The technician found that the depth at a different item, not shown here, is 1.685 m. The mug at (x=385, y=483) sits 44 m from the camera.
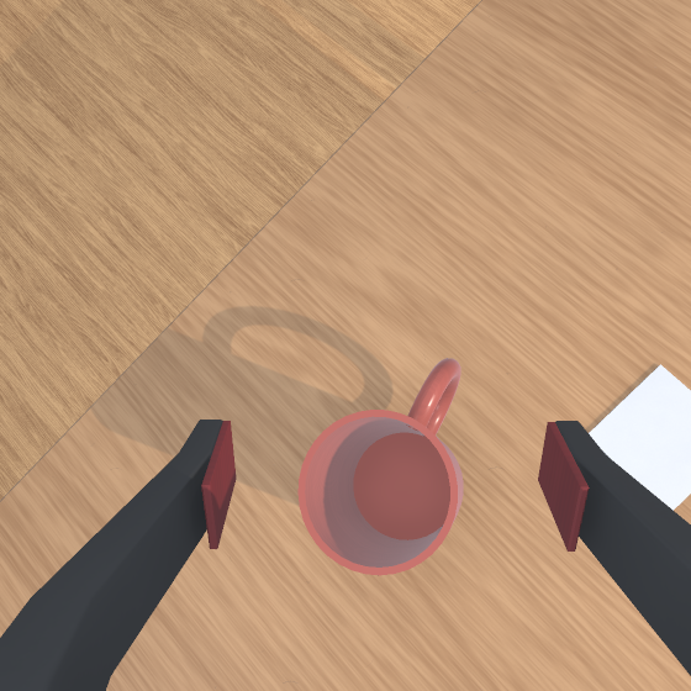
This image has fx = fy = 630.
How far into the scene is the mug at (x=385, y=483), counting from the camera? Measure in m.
It looks closer to 0.363 m, so I'd double-check that 44 m.
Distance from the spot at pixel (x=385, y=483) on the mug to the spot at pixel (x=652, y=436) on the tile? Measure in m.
Roughly 0.148 m.
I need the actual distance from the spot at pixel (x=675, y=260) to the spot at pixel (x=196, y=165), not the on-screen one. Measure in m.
Roughly 1.274 m.
